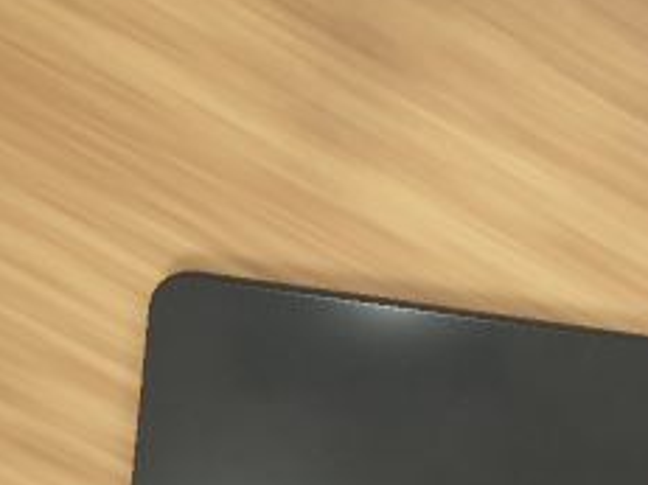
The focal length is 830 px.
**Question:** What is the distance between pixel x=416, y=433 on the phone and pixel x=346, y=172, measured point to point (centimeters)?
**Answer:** 7.3 centimetres.

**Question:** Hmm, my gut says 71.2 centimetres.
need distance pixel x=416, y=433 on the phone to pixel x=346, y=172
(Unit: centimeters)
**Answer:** 7.3 centimetres.

